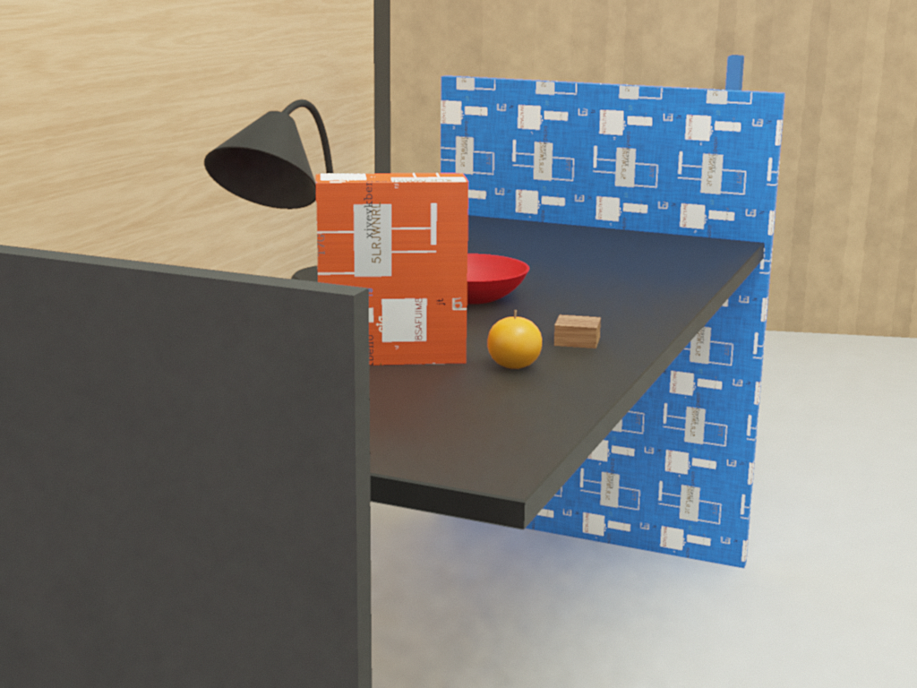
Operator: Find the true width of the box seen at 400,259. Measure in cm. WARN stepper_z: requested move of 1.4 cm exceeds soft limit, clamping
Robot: ~17 cm.
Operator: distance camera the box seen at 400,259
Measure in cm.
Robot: ~153 cm.
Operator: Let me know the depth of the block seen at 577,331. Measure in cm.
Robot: ~164 cm.
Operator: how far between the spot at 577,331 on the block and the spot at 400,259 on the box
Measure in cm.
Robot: ~25 cm.
